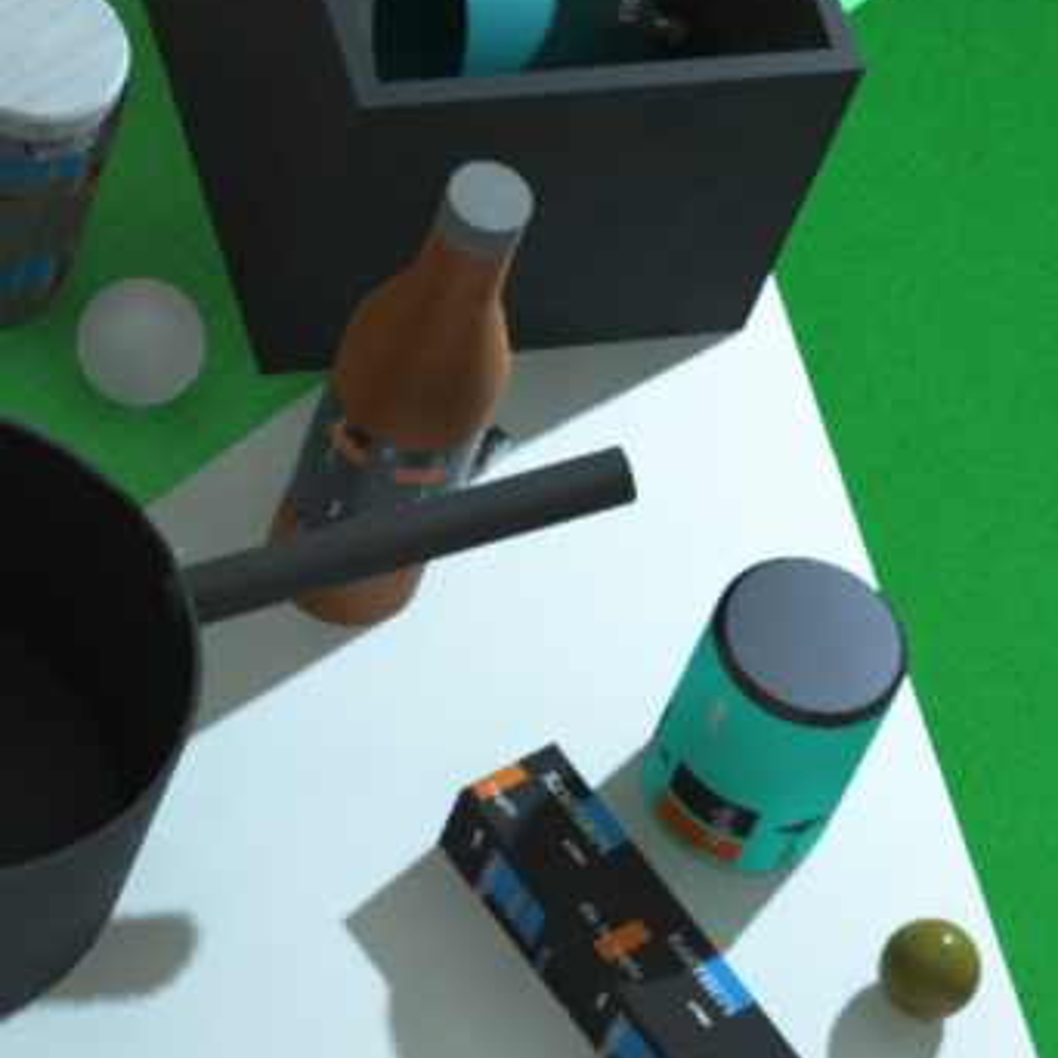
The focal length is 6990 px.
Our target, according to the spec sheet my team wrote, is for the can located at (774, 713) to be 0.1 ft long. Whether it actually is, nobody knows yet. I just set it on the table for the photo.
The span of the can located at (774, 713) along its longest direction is 0.4 ft.
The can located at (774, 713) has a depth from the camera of 8.2 ft.
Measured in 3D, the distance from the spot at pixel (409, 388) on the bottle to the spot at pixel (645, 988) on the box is 0.8 ft.
